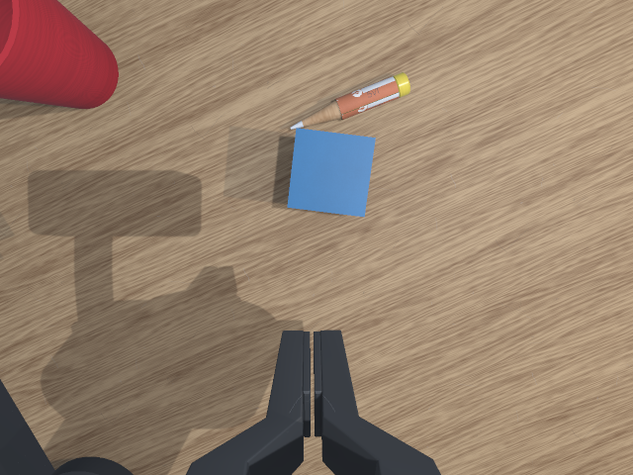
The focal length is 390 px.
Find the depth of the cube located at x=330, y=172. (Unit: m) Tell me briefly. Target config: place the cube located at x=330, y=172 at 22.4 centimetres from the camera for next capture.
The distance between the lens and the cube located at x=330, y=172 is 0.248 m.
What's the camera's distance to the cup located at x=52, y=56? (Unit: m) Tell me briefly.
The cup located at x=52, y=56 sits 0.21 m from the camera.
